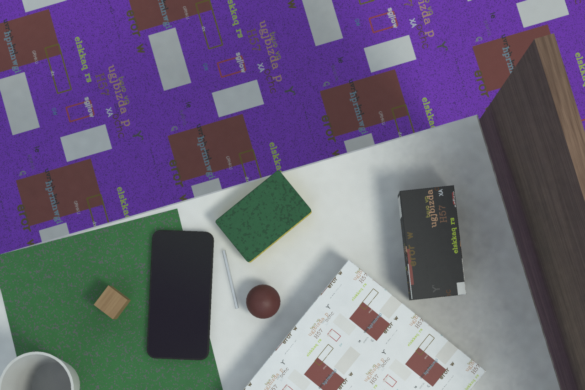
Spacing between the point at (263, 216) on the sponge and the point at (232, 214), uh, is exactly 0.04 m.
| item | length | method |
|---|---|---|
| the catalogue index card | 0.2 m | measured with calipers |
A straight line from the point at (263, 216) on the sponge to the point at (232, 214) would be 0.04 m long.
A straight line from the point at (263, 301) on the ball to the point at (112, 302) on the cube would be 0.19 m long.
